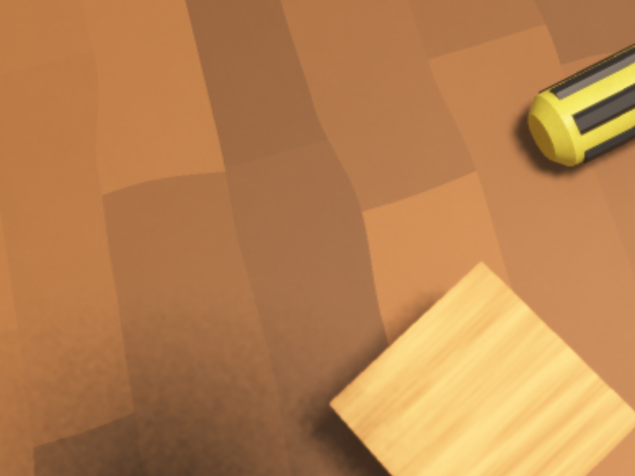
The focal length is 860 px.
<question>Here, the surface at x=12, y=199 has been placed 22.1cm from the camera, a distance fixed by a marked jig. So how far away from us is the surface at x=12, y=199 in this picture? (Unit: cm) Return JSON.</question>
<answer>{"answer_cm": 22.1}</answer>
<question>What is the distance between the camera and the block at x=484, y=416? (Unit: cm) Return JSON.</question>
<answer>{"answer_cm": 15.7}</answer>
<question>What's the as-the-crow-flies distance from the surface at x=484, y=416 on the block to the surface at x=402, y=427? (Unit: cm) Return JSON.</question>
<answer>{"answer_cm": 1.5}</answer>
